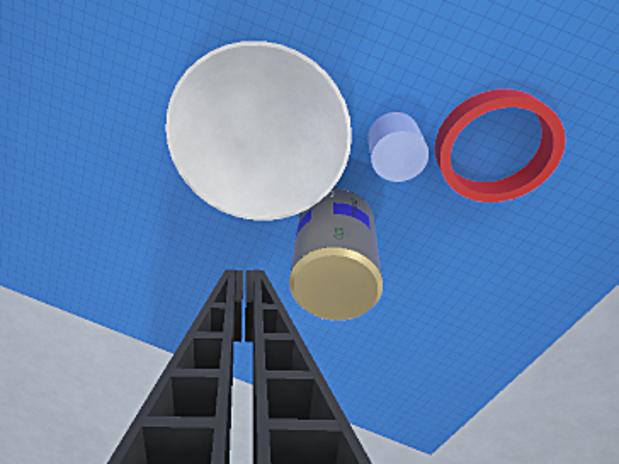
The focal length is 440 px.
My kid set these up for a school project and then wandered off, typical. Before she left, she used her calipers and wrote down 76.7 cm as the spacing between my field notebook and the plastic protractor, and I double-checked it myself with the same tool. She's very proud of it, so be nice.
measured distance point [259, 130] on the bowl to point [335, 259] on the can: 14.5 cm
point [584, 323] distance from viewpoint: 140 cm
